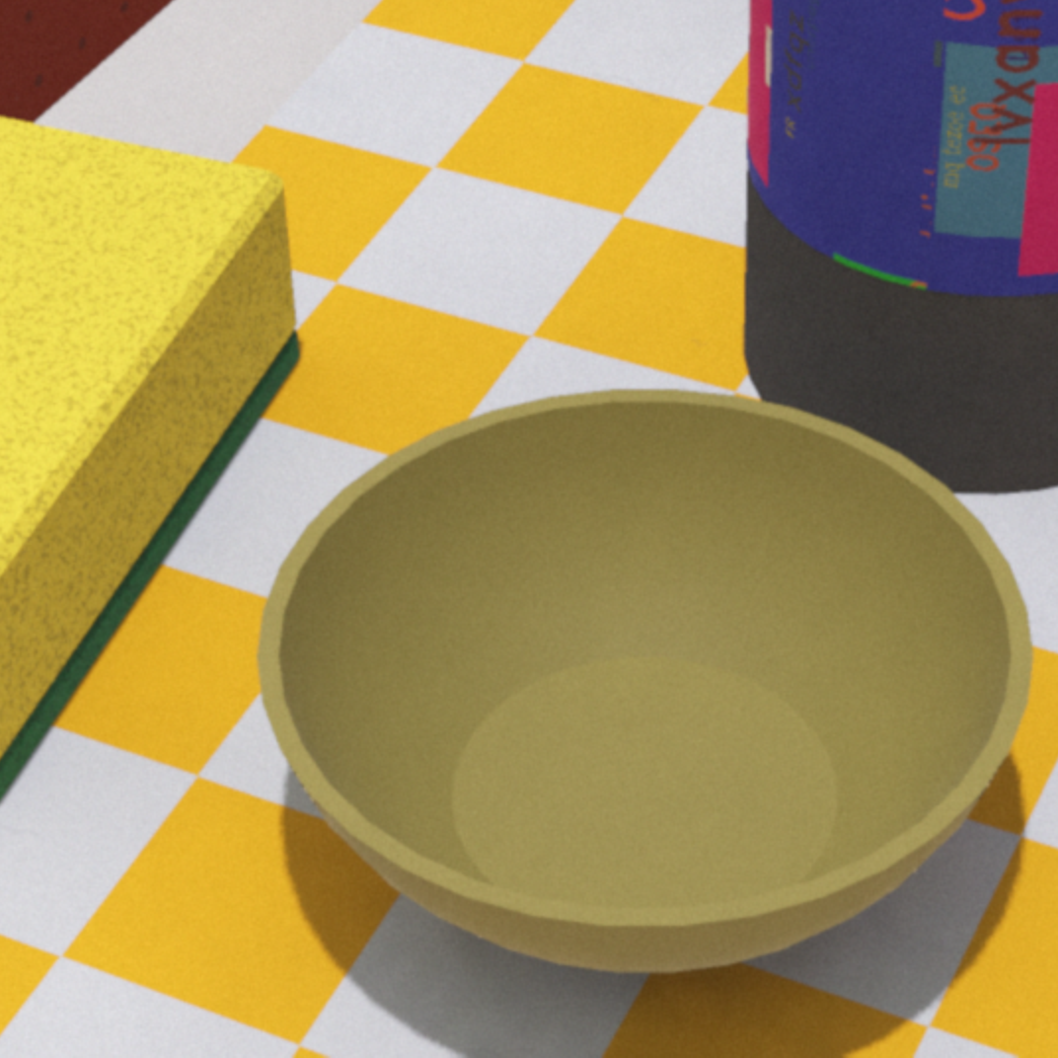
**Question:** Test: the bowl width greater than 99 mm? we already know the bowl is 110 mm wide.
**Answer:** yes

